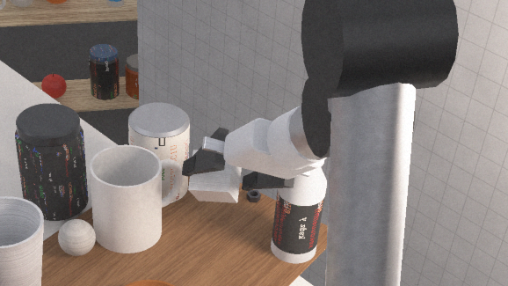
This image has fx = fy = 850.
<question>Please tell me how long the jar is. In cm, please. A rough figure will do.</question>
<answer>14 centimetres</answer>
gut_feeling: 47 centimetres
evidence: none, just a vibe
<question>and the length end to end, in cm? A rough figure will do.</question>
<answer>14 centimetres</answer>
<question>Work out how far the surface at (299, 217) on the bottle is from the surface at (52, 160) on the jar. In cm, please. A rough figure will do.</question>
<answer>29 centimetres</answer>
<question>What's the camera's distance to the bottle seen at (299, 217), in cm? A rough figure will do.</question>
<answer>98 centimetres</answer>
